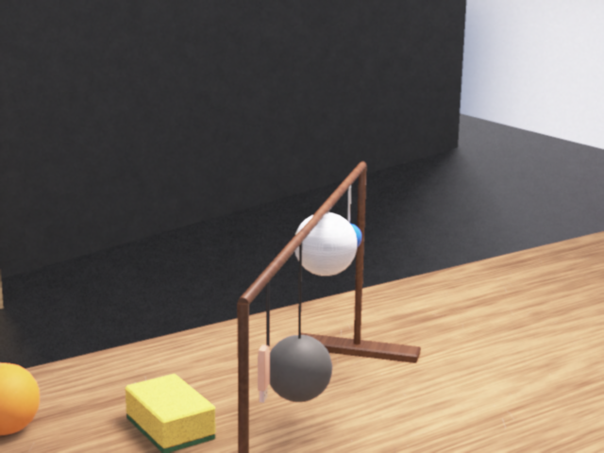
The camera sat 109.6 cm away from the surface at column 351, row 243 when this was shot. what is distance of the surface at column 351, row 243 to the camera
According to the information above, 109.6 cm.
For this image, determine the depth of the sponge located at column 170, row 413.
109.5 cm from the camera.
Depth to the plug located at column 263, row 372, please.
That's 91.3 cm.
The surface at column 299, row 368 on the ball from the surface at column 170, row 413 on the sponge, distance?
It comes to 16.9 cm.
